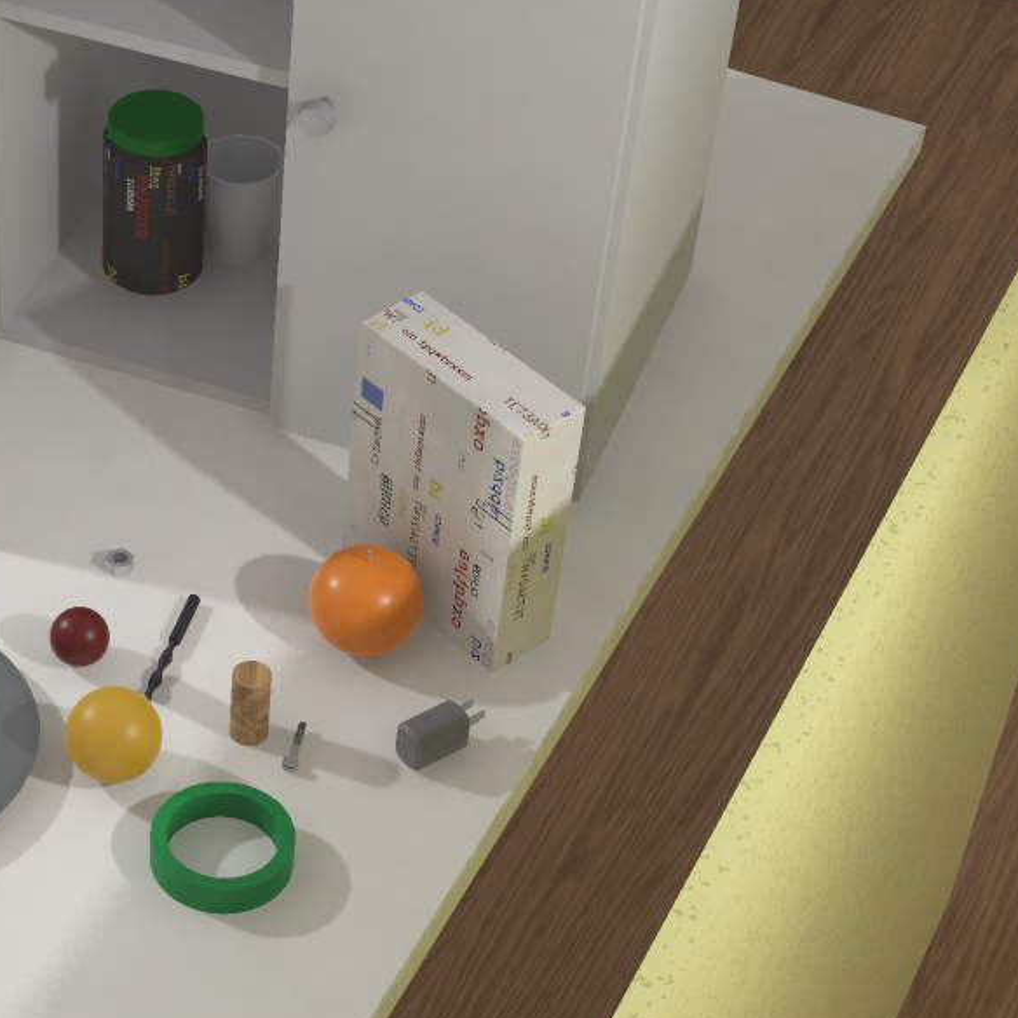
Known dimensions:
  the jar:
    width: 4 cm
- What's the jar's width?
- 4 cm.
